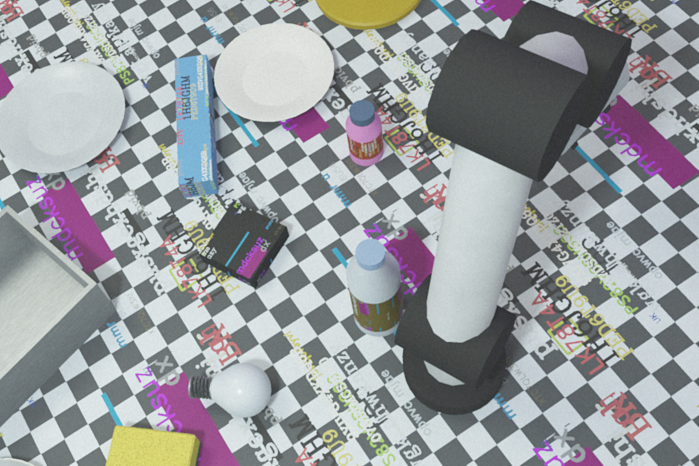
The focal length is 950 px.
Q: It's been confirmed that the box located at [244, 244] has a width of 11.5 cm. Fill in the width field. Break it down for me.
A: Real span = 11.5 cm (given)
Answer: 11.5 cm
